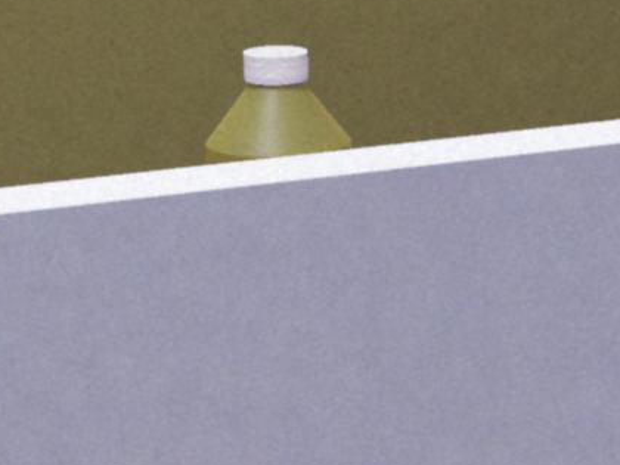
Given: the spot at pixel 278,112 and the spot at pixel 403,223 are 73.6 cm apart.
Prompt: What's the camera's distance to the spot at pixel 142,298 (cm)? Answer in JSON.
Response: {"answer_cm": 52}

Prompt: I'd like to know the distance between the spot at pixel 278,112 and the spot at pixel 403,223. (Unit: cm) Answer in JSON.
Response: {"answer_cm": 73.6}

